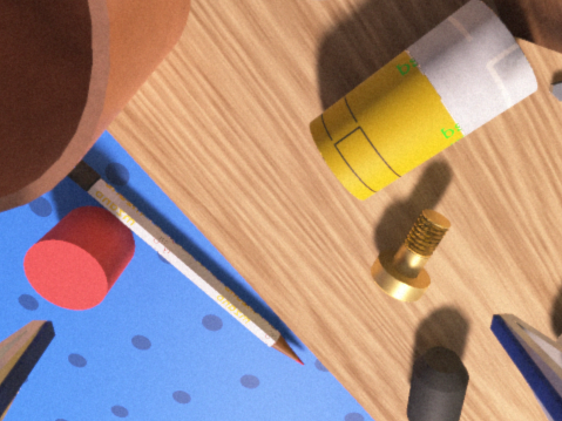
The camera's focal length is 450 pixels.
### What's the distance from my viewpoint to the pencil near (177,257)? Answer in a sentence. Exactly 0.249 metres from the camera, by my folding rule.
Along the camera's viewing axis, the pencil near (177,257) is 0.249 metres out.

